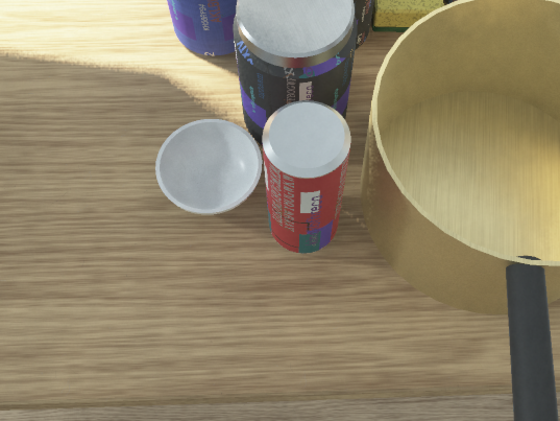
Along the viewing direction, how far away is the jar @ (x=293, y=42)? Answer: 43.2 centimetres
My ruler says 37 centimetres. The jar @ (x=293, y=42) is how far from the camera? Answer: 37 centimetres
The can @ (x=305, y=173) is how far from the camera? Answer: 33.6 centimetres
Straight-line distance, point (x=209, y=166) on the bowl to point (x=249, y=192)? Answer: 4.6 centimetres
